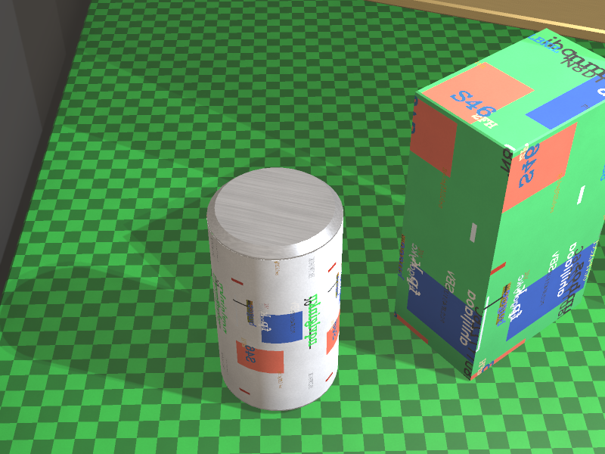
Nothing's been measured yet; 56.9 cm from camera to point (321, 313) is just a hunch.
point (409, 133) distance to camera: 69.6 cm
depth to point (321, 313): 46.5 cm
